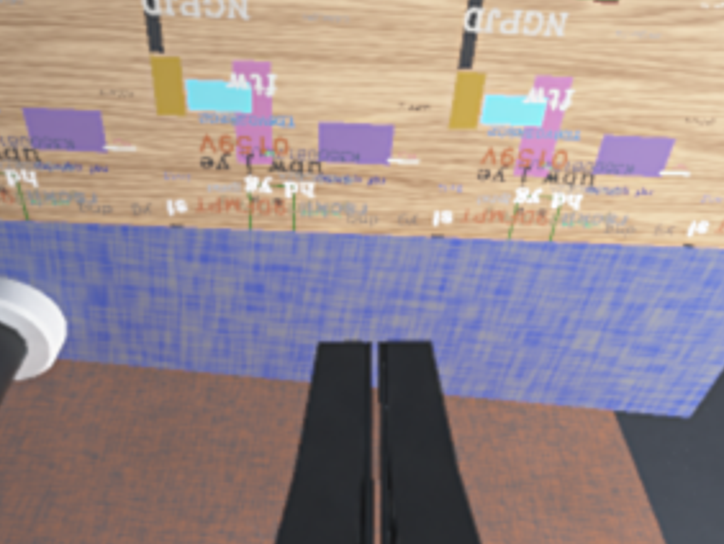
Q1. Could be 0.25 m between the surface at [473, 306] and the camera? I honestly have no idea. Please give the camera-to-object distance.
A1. 0.495 m.

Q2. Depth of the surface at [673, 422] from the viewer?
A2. 2.02 m.

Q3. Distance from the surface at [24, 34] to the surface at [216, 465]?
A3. 0.423 m.

